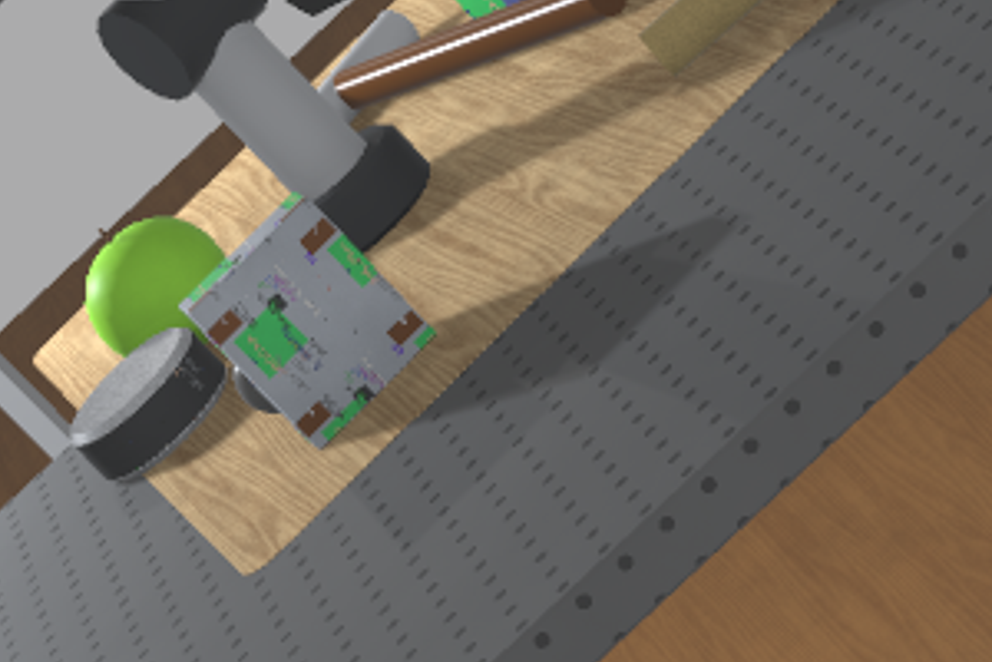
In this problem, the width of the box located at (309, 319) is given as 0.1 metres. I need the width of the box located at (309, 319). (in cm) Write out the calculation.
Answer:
Physical size ≈ 10.0 cm (as stated)
No estimate is needed, so the answer is 10.0 cm.
